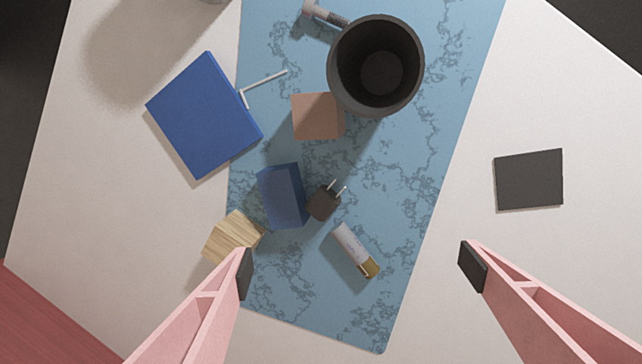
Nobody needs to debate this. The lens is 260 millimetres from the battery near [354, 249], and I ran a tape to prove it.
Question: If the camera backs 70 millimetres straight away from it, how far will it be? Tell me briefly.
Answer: That comes to 330 millimetres.

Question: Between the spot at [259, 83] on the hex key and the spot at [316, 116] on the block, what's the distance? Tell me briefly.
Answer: 69 millimetres

